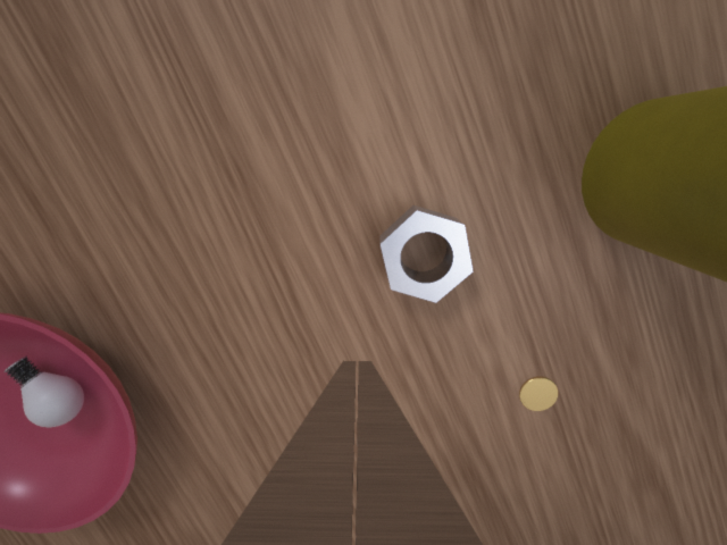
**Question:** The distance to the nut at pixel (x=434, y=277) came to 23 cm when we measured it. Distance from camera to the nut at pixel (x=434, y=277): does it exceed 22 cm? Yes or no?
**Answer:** yes

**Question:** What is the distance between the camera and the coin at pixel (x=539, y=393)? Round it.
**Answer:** The coin at pixel (x=539, y=393) sits 26 cm from the camera.

